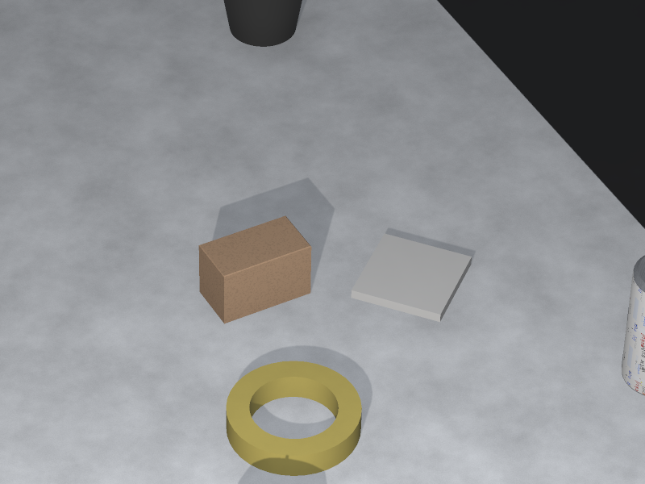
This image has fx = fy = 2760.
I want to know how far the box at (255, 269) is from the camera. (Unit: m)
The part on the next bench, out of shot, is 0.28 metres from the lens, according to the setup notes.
~2.44 metres

